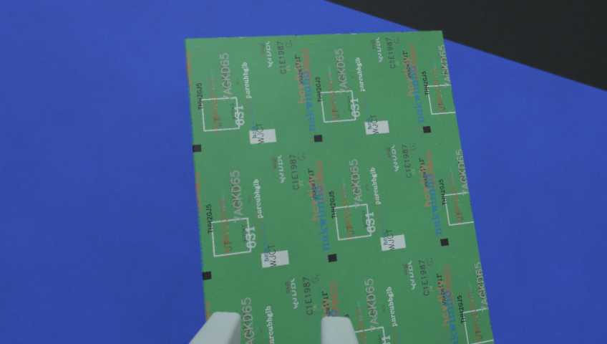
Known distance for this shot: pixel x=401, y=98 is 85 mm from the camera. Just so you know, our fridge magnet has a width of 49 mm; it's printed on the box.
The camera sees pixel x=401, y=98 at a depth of 85 mm.
